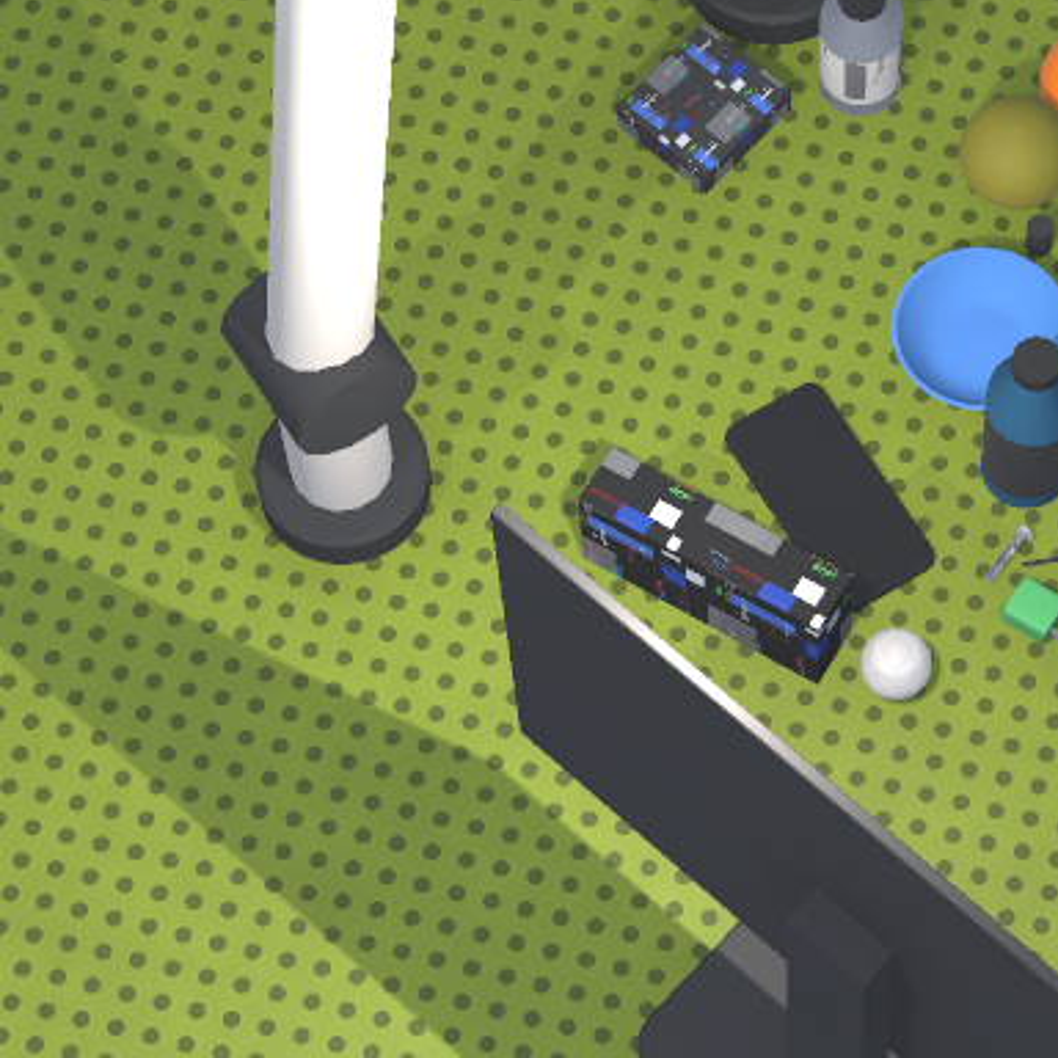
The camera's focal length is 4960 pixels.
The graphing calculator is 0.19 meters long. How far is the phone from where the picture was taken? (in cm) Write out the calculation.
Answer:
True span ≈ 14.2 cm
Edge pixels: (767, 406), (892, 588)
Apparent span = √((892 − 767)² + (588 − 406)²) = 221 px
Depth = focal length × true span / apparent span = 4960 × 14.2 / 221 = 318.7 cm
